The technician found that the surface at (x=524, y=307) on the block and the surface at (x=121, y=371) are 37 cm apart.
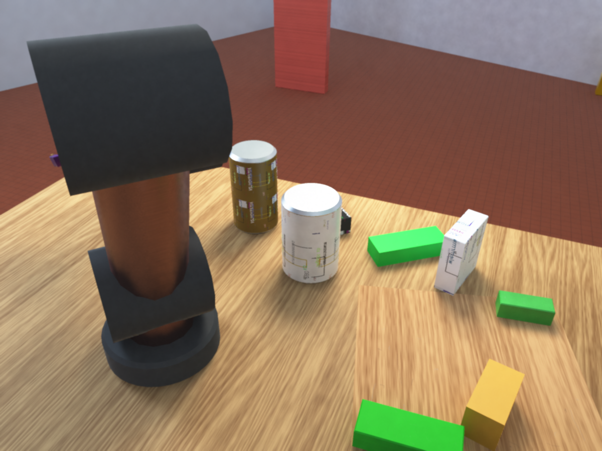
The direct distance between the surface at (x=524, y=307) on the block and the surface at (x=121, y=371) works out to 37 cm.
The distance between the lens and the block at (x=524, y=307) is 48 cm.
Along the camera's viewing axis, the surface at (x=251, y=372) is 44 cm out.
